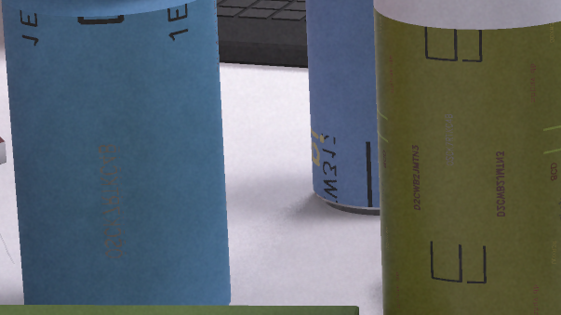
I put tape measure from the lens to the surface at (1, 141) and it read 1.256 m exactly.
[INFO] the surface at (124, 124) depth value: 0.994 m
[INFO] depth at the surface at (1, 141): 1.256 m
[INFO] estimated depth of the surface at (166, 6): 0.989 m
